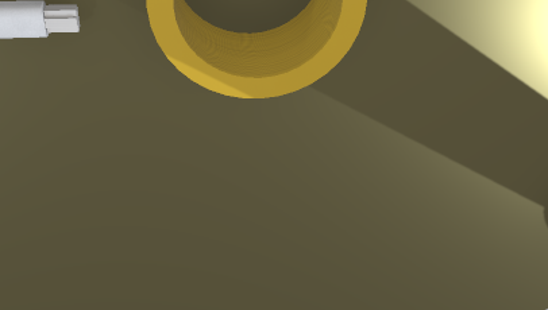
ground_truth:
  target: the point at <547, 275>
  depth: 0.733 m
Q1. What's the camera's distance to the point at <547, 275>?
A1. 0.733 m

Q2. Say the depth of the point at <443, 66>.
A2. about 0.573 m

